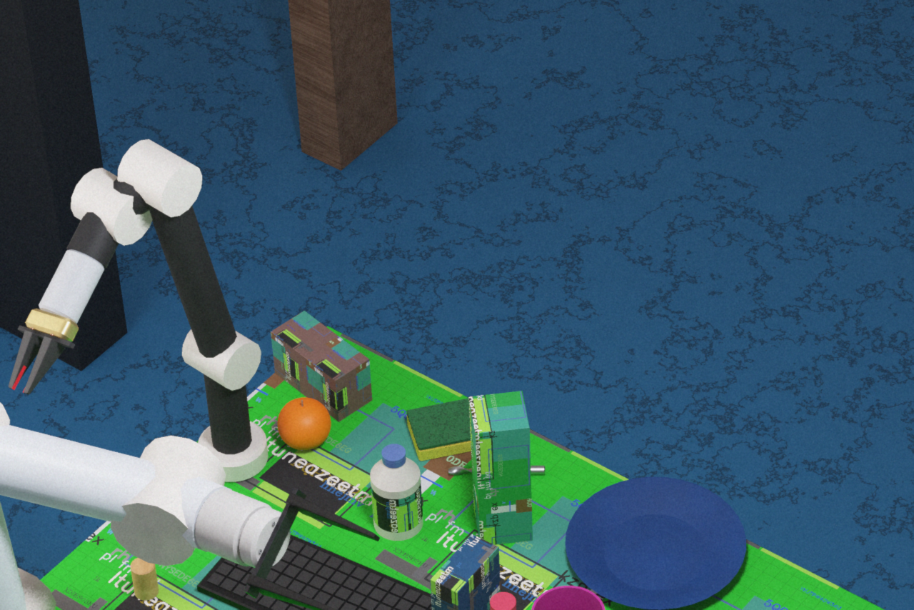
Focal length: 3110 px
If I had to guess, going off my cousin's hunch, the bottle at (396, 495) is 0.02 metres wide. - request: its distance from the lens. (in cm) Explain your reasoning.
Real span ≈ 6.2 cm
Edges: (371, 494), (421, 490)
Span in pixels = sqrt((421 - 371)^2 + (494 - 490)^2) = 50 px
Distance from the camera = focal length * real span / span in pixels = 3110 * 6.2 / 50 = 385.6 cm
